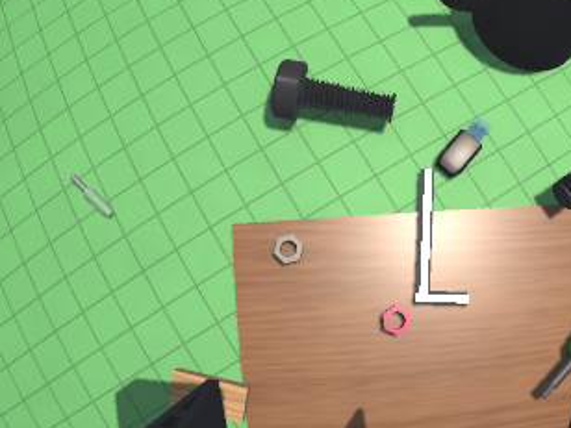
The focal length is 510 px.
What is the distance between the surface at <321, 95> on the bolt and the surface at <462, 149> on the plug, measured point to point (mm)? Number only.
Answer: 95
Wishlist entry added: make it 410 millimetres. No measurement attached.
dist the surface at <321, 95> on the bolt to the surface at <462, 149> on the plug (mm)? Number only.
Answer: 95
